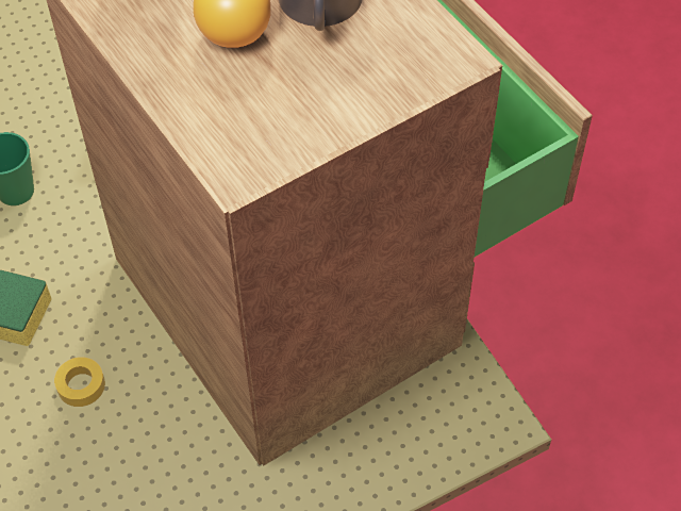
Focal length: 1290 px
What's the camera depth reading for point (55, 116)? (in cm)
179.9 cm
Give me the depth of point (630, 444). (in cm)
232.2 cm
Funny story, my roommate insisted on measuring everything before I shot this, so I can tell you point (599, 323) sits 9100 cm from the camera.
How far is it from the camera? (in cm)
Roughly 246.6 cm. The 9100 cm figure must have the wrong number or unit.
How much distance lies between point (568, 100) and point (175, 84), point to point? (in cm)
44.8 cm
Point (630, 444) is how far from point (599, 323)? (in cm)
25.7 cm
